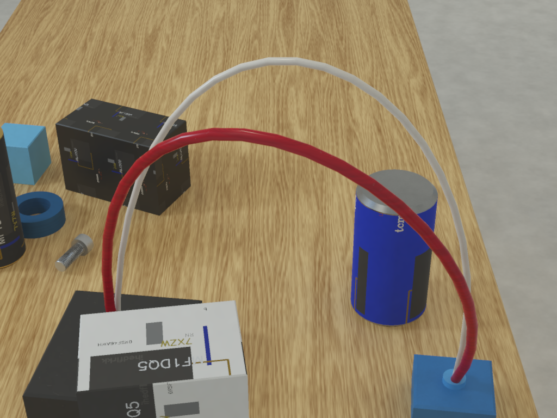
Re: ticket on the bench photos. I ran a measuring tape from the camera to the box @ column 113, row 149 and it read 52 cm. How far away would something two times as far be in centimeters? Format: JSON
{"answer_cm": 104}
